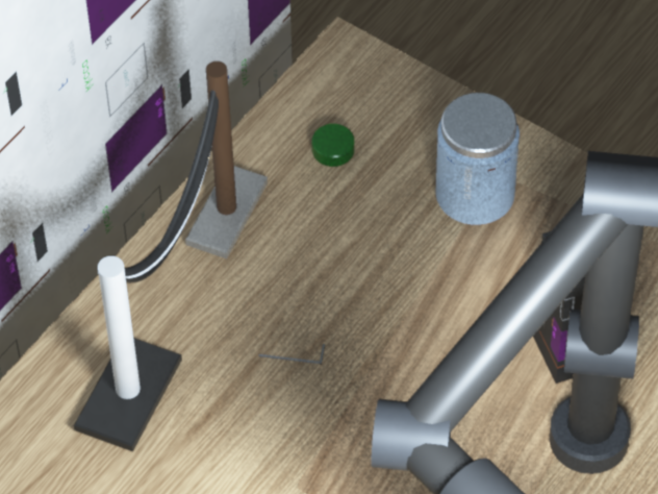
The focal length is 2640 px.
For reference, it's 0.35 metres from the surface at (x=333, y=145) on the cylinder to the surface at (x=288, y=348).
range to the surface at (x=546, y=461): 3.66 metres.
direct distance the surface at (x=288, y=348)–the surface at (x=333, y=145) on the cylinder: 0.35 metres.
